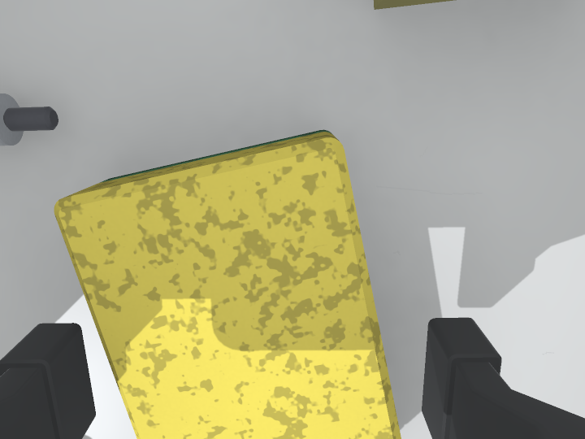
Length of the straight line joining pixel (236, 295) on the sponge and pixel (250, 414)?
Close to 2.9cm.
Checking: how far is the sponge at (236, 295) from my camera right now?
It's roughly 9.8cm from the lens.
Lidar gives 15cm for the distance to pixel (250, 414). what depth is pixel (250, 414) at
15cm, as you mentioned.
